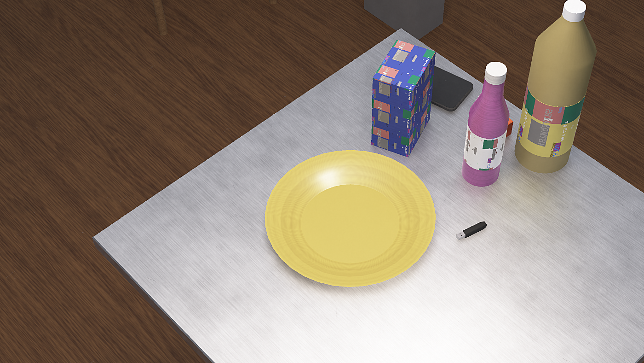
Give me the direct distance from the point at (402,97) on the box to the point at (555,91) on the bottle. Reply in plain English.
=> Somewhere around 0.23 metres.
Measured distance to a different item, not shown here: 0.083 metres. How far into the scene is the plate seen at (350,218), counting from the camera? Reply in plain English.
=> Its depth is about 1.52 metres.
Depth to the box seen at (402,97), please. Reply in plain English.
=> Approximately 1.5 metres.
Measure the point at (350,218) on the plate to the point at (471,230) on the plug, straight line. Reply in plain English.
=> They're about 0.19 metres apart.
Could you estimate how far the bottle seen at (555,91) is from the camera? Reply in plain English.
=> The camera is 1.43 metres from the bottle seen at (555,91).
